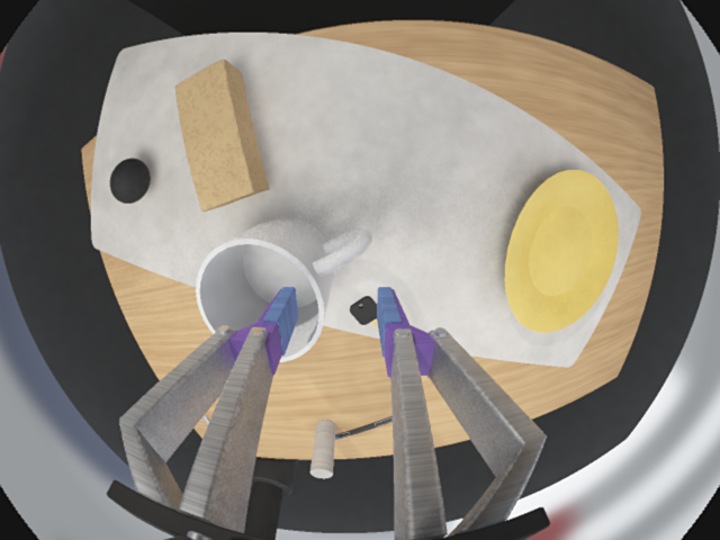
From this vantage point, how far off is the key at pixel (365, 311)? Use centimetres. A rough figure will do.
23
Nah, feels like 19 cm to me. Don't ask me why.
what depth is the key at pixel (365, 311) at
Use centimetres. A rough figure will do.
23
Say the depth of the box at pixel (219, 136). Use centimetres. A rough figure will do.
15
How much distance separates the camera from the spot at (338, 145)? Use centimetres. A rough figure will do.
18
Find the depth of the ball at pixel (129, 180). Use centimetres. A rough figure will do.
15
